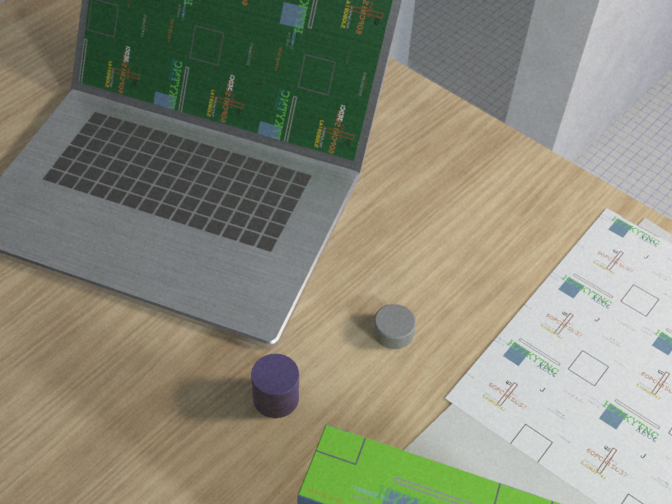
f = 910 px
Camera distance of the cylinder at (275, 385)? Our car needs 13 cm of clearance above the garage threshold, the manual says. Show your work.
Physical size ≈ 5.7 cm
Endpoints: (275, 353), (275, 417)
Apparent size = 417 - 353 = 64 px
Depth = focal length * physical size / apparent size = 910 * 5.7 / 64 = 81.0 cm
